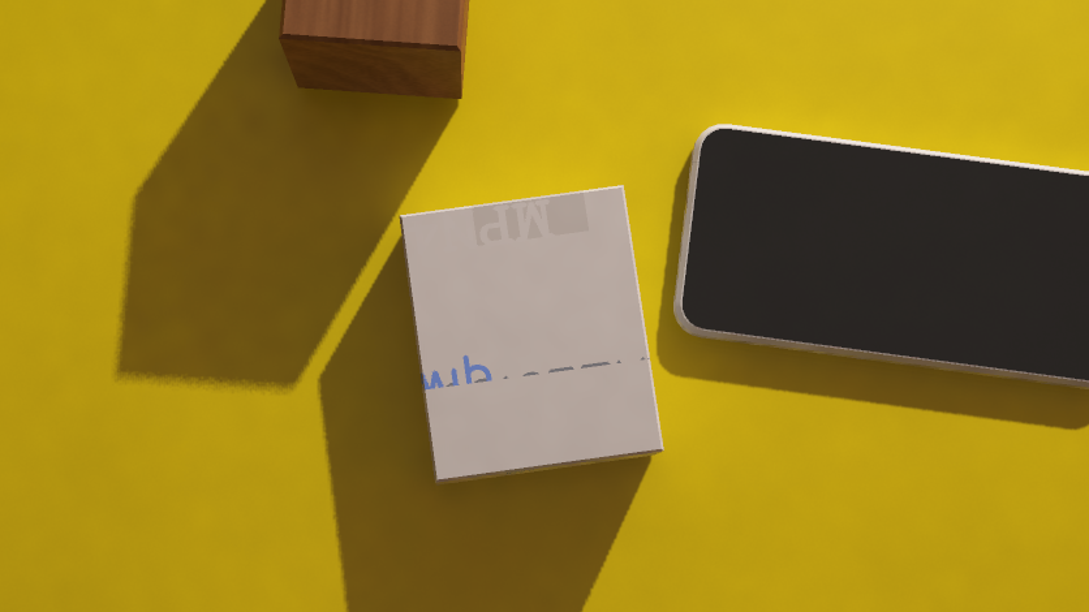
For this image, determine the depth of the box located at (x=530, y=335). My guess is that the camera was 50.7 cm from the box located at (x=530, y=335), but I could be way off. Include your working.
True span ≈ 7.1 cm
Opposite edges: (416, 350), (642, 319)
Apparent span = √((642 − 416)² + (350 − 319)²) = 228 px
Focal length ≈ 1560 px
Depth = focal length × true span ÷ apparent span = 1560 × 7.1 ÷ 228 = 48.6 cm
